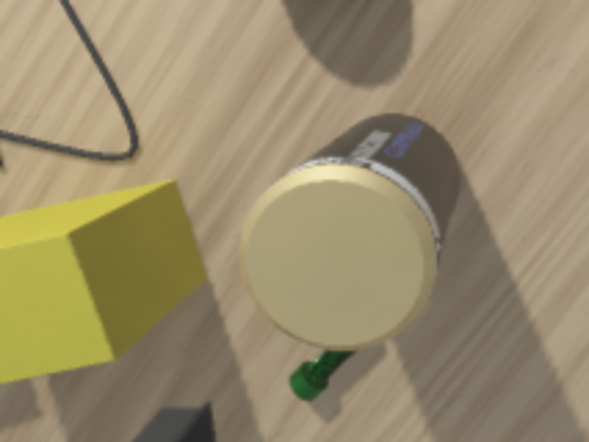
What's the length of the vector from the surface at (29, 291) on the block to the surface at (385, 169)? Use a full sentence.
A string stretched from the surface at (29, 291) on the block to the surface at (385, 169) would measure 6.1 inches.
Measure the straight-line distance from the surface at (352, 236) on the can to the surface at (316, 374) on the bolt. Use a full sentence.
A straight line from the surface at (352, 236) on the can to the surface at (316, 374) on the bolt would be 6.4 inches long.
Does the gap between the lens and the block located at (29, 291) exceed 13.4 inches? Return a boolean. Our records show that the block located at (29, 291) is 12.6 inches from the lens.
False.
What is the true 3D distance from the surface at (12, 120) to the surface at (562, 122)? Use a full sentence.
Taking depth into account, the surface at (12, 120) and the surface at (562, 122) are 11.1 inches apart.
